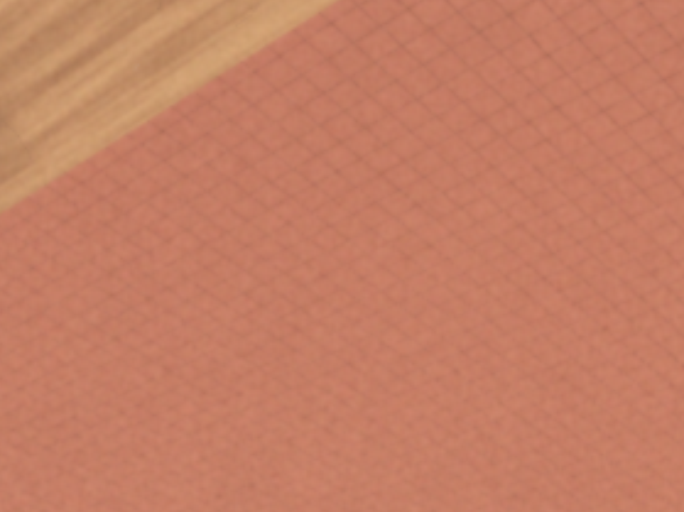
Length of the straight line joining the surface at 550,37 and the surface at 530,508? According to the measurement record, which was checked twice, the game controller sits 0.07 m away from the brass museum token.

~1.18 m.

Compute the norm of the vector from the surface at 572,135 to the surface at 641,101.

~0.1 m.

